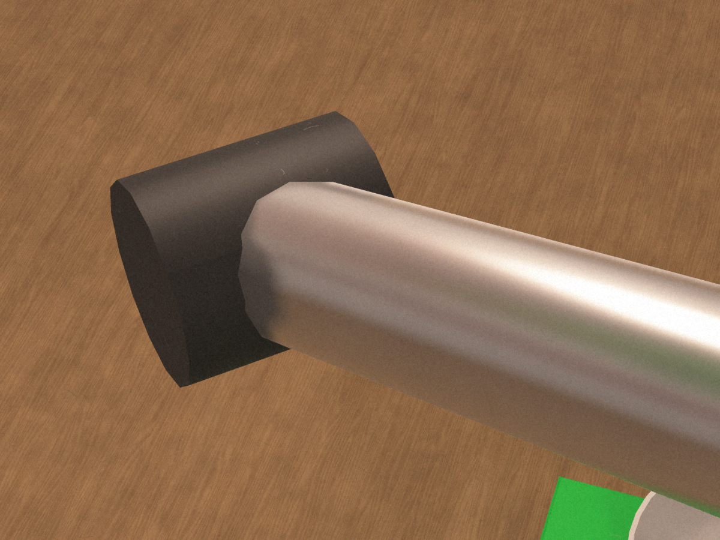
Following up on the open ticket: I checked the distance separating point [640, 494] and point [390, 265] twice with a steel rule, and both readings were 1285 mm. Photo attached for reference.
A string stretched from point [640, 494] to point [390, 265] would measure 1285 mm.
